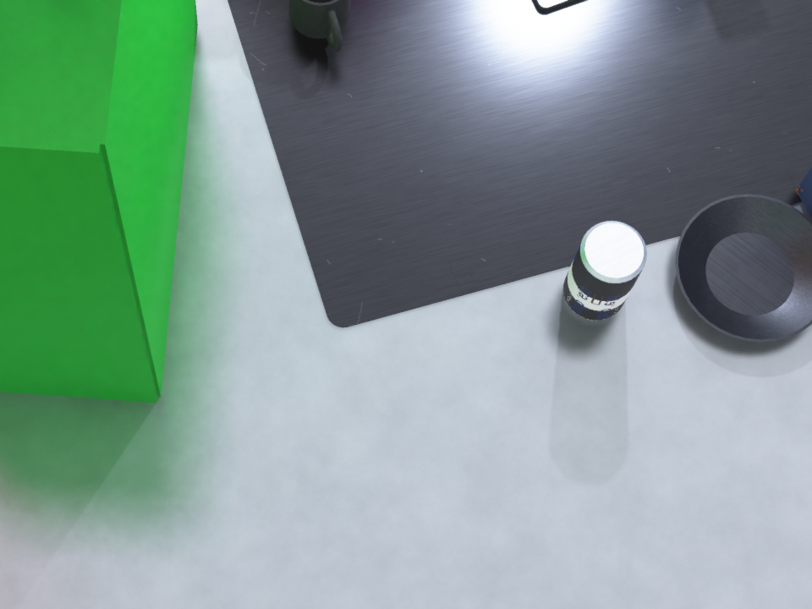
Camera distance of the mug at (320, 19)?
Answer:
195 centimetres
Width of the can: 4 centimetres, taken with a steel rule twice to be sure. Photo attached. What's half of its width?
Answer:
2 centimetres
